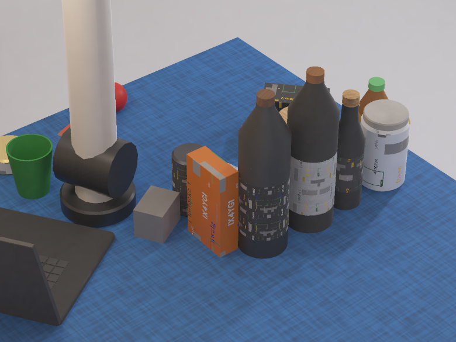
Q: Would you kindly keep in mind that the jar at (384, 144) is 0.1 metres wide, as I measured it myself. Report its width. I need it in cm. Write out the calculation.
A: Physical size ≈ 10.0 cm (from the question)
No estimate is needed, so the answer is 10.0 cm.
